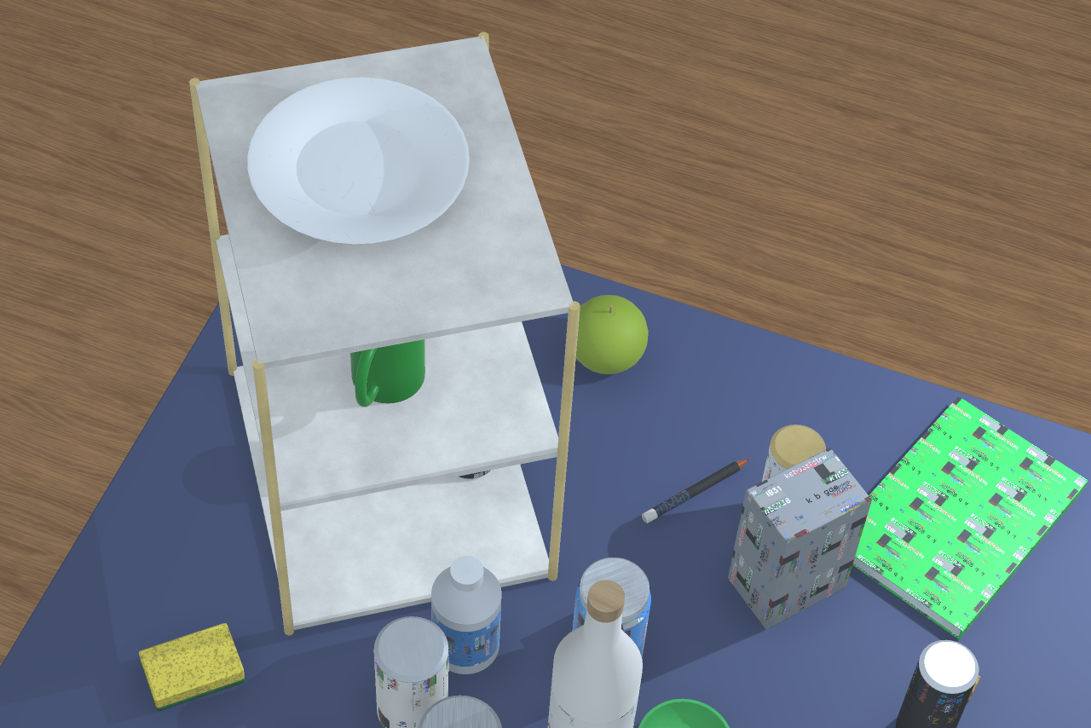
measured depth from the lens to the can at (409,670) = 191cm.
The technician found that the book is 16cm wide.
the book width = 16cm.
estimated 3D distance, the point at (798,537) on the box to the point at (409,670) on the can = 37cm.
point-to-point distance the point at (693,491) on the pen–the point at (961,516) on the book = 27cm.
